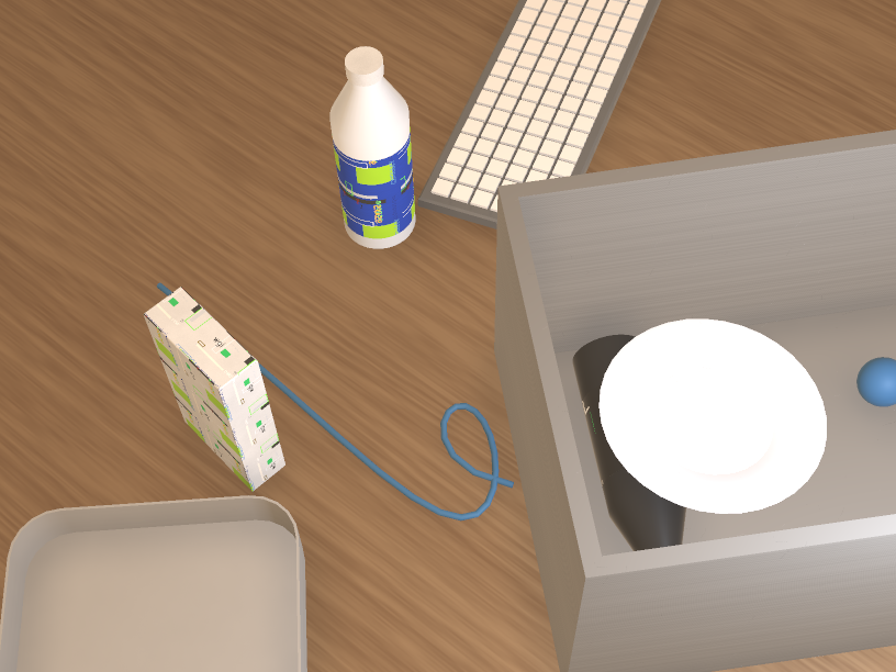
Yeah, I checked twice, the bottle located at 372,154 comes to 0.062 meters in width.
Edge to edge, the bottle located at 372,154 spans 0.062 meters.
